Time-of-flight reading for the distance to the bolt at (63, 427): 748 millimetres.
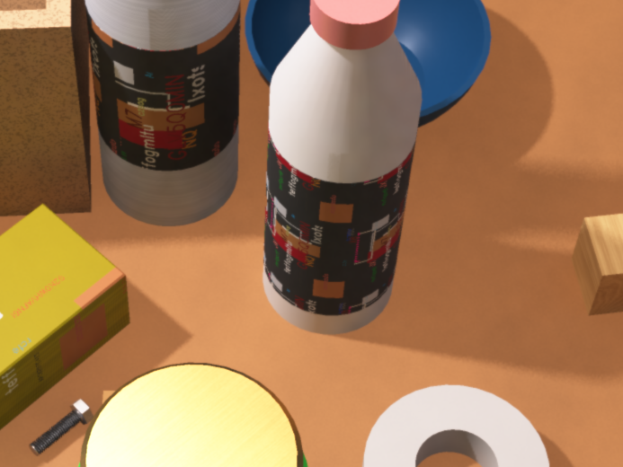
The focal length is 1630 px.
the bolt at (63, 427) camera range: 748 millimetres.
